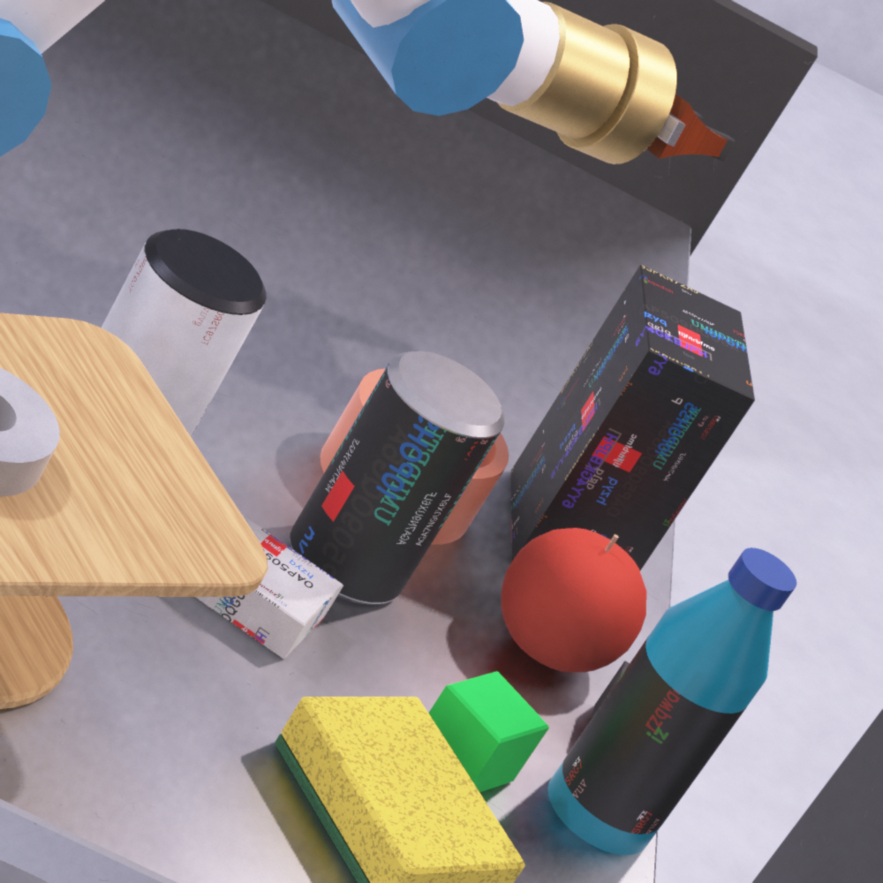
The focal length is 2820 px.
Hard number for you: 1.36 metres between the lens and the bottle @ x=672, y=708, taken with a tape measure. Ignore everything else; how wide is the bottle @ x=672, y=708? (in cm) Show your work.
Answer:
Depth = 136.0 cm (as stated)
Edge pixels: (630, 663), (728, 732)
Apparent span = sqrt((728 - 630)^2 + (732 - 663)^2) = 120 px
True span = depth * apparent span / focal length = 136.0 * 120 / 2820 = 5.8 cm
